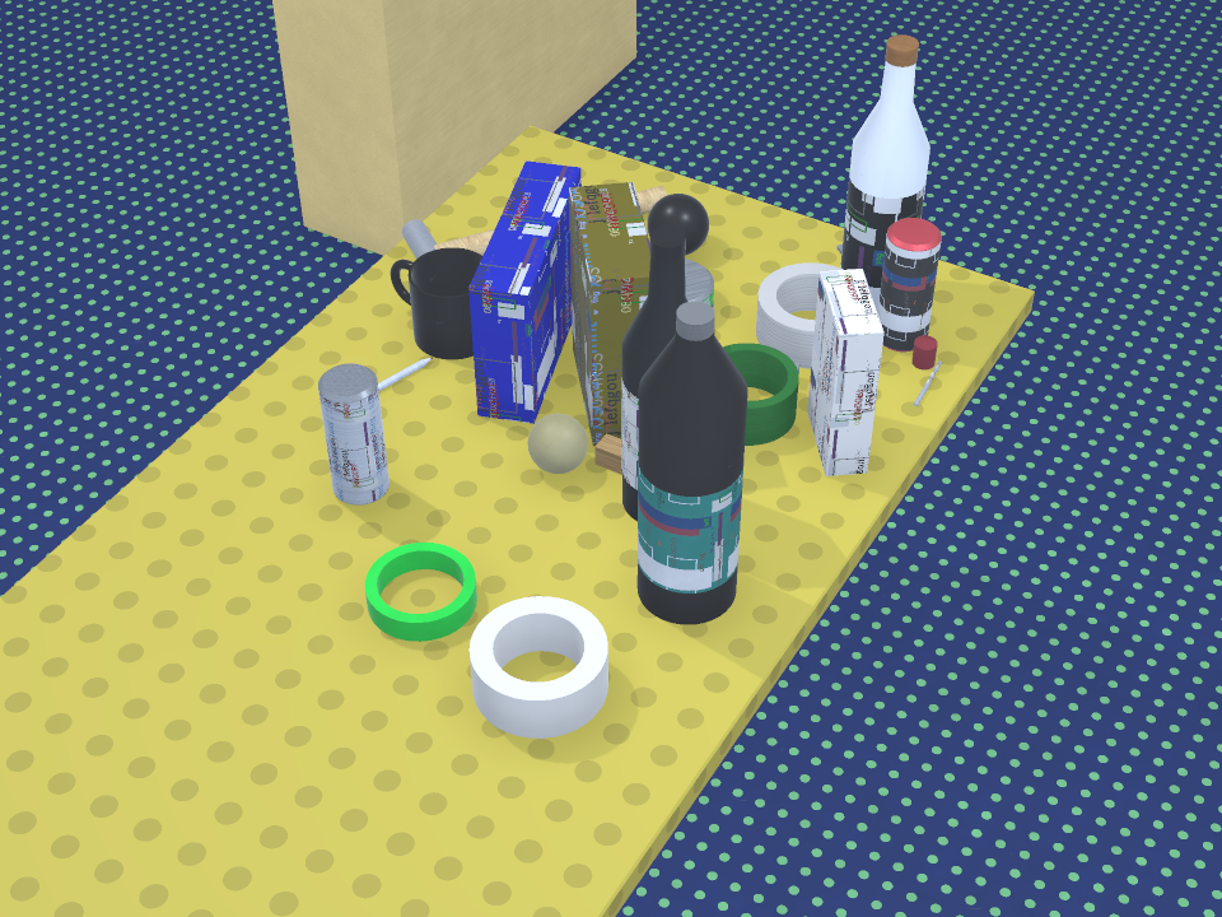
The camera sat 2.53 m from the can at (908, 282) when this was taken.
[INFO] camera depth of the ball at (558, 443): 2.39 m
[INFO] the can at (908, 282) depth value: 2.53 m
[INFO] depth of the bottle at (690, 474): 2.08 m
